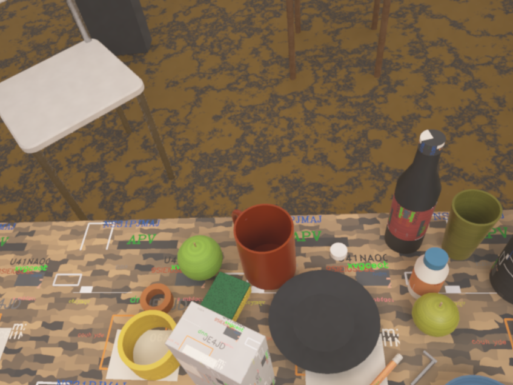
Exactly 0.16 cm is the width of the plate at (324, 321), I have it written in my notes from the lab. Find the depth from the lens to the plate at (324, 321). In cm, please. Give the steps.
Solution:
0.16 cm can't be right, so I'll go by the picture.
True size: about 16.3 cm
Edge pixels: (268, 321), (380, 321)
Size in pixels = 380 - 268 = 112 px
Focal length: about 440 px
Distance from the camera = focal length * true size / size in pixels = 440 * 16.3 / 112 = 64.0 cm
